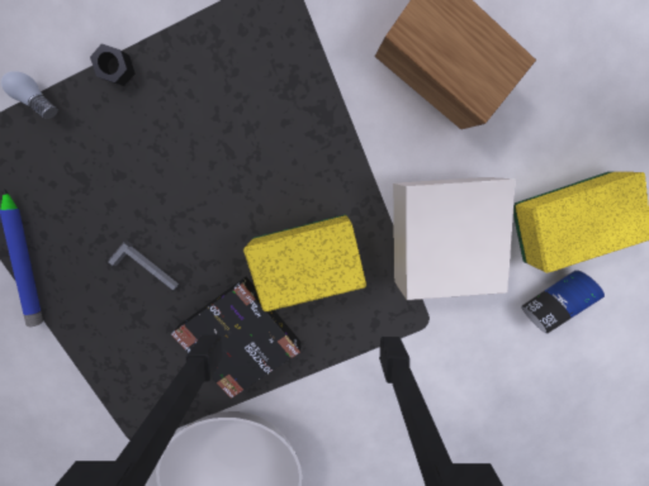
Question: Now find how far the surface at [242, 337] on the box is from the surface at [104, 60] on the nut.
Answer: 0.268 m

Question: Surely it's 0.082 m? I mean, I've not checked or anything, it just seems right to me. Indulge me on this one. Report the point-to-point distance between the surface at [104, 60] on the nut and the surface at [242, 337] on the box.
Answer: 0.268 m

